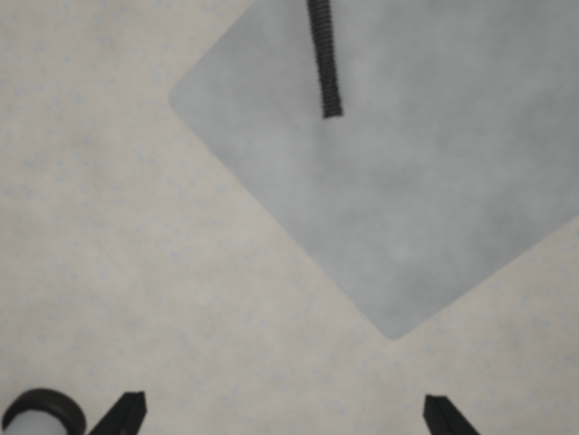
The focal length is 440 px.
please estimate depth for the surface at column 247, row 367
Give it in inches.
The surface at column 247, row 367 sits 18.5 inches from the camera.
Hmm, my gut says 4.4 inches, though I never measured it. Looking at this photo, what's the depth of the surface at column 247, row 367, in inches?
The surface at column 247, row 367 has a depth from the camera of 18.5 inches.
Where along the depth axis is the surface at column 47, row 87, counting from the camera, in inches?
The distance from the camera to the surface at column 47, row 87 is 15.3 inches.
